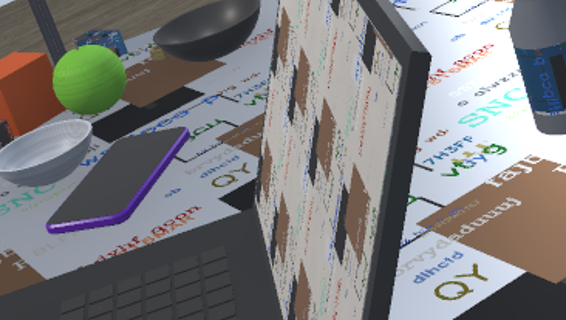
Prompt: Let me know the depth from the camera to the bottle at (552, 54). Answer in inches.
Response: 32.3

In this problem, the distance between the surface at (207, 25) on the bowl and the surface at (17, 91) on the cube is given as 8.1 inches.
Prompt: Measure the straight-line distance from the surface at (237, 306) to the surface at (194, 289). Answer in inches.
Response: 1.7

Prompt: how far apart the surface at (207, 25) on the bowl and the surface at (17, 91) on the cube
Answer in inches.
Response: 8.1

